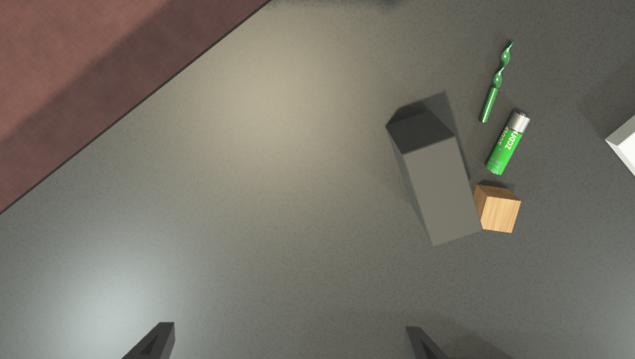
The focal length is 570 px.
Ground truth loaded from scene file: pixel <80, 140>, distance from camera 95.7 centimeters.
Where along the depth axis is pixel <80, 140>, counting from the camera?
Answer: 95.7 centimeters
